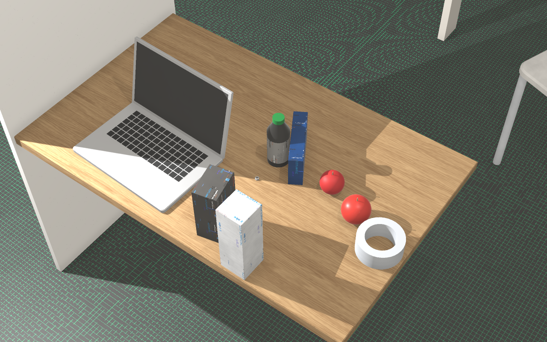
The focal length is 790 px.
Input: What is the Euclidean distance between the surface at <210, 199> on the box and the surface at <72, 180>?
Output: 0.81 m
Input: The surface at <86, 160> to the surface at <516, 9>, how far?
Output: 2.21 m
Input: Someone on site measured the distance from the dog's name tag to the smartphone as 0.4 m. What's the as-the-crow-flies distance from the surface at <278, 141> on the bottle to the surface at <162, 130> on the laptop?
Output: 0.34 m
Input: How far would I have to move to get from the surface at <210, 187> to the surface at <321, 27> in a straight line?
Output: 1.78 m
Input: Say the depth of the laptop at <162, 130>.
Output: 2.11 m
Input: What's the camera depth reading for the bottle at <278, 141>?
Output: 1.97 m
